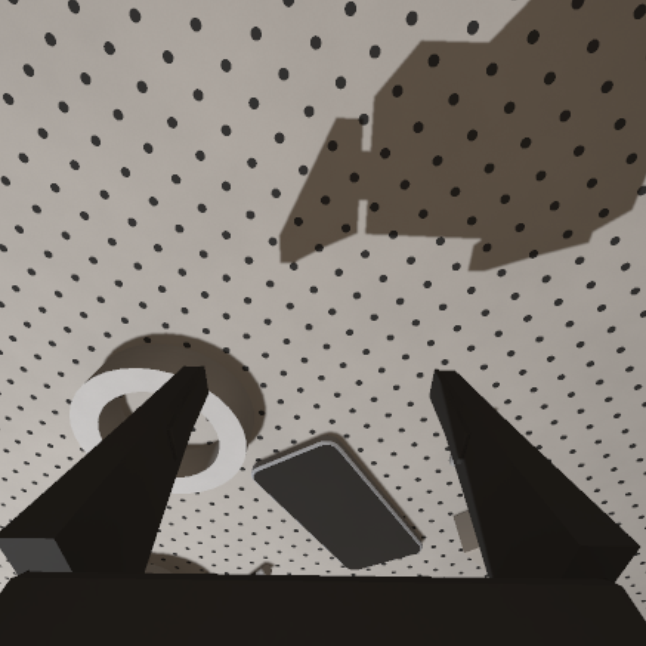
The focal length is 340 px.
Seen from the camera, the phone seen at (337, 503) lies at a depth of 27.1 centimetres.
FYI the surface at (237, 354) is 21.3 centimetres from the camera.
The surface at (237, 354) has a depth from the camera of 21.3 centimetres.
